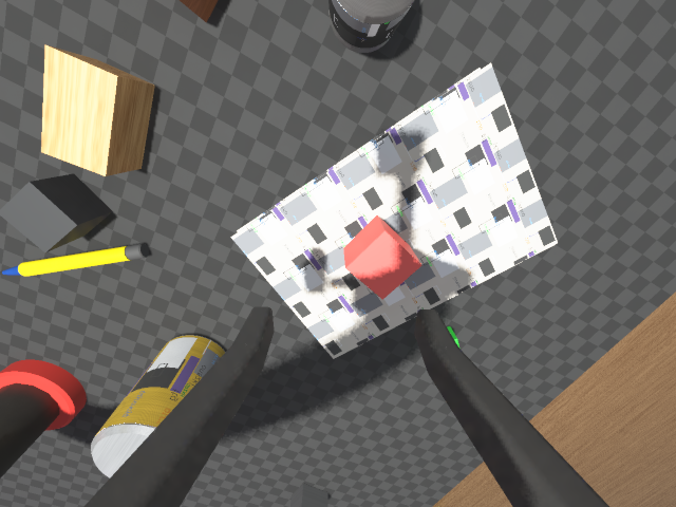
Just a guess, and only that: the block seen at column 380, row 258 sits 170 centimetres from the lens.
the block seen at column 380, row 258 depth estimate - 22 centimetres
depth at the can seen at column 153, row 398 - 23.9 centimetres
